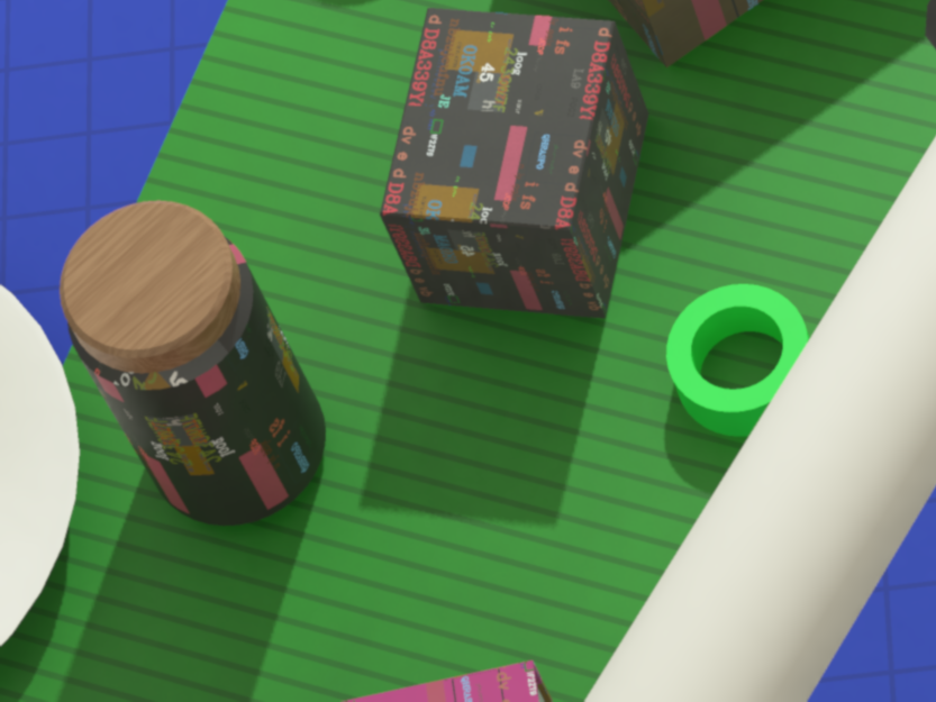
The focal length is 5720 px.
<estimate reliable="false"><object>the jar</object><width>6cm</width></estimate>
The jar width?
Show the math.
Depth: about 189.0 cm
Edges: (110, 409), (273, 316)
Size in pixels = sqrt((273 - 110)^2 + (409 - 316)^2) = 188 px
True size = depth * size in pixels / focal length = 189.0 * 188 / 5720 = 6.2 cm
